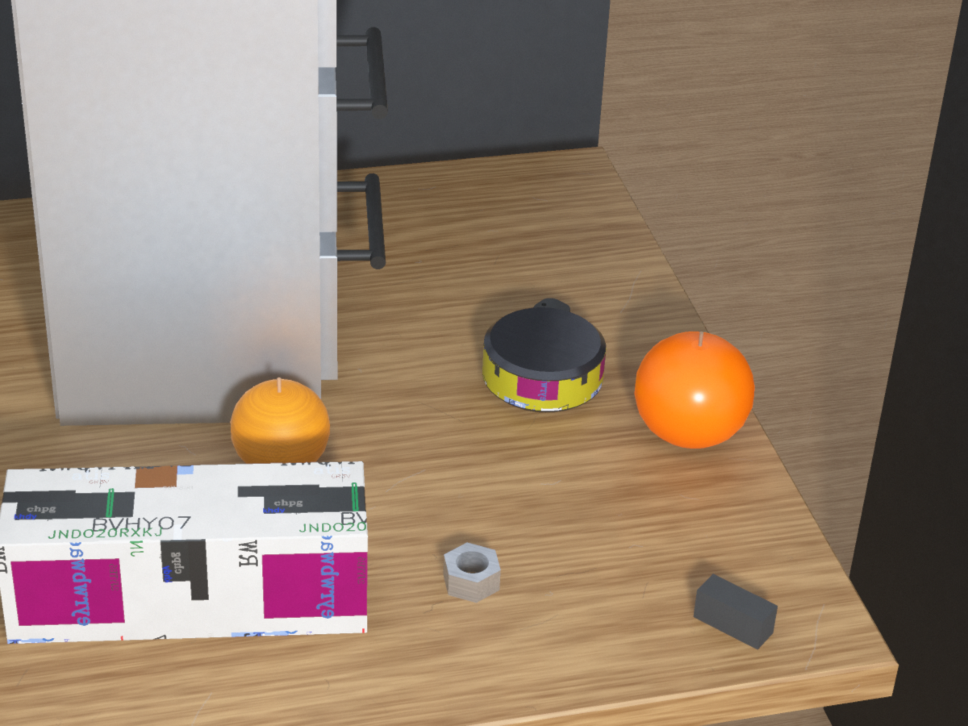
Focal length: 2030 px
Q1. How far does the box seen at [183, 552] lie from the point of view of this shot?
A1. The depth is 1.161 m.

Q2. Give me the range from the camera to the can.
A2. About 1.383 m from the camera.

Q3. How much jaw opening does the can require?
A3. Looks like 0.083 m.

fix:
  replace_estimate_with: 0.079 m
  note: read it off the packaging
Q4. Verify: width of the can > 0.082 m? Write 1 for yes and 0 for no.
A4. 0

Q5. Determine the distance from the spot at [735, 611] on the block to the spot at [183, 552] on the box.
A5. Straight line: 0.312 m.

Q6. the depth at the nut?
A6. The depth is 1.194 m.

